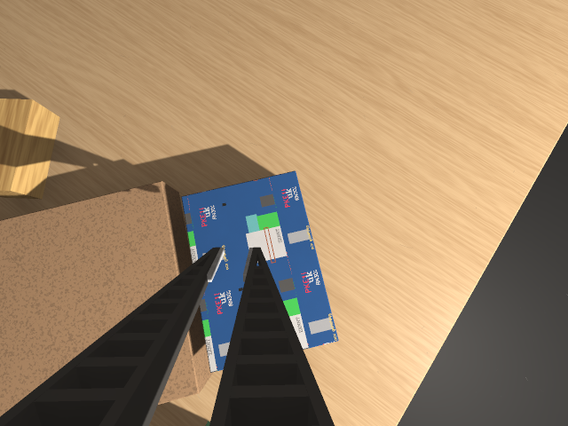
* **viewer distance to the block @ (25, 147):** 25.1 centimetres
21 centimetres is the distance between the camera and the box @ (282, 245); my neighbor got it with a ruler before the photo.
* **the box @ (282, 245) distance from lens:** 21 centimetres
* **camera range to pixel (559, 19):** 30.4 centimetres
